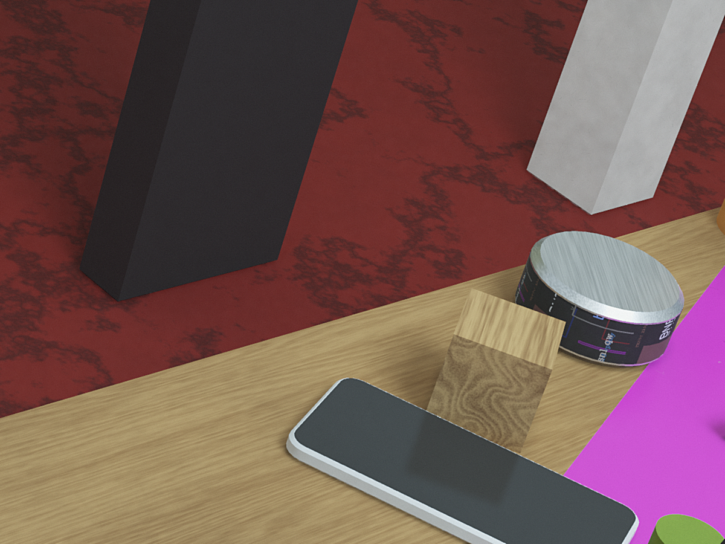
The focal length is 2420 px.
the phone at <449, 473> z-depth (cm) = 111.5
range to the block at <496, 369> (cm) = 114.5
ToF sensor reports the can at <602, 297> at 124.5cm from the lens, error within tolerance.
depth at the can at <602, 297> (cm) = 124.5
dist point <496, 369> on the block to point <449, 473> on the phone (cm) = 6
